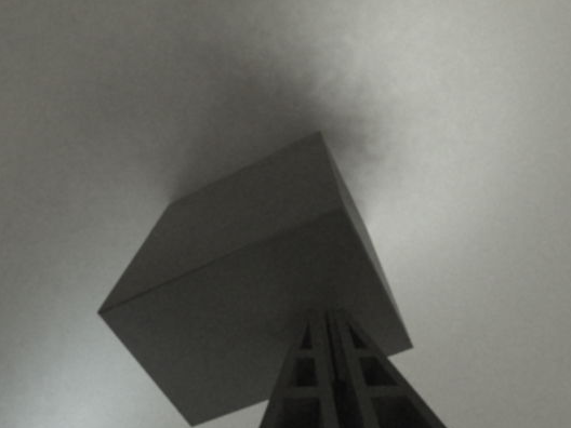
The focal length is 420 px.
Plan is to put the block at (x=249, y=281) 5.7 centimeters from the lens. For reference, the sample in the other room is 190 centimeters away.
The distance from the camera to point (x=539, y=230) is 16.8 centimeters.
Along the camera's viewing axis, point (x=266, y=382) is 11 centimeters out.
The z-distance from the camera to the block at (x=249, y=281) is 9.7 centimeters.
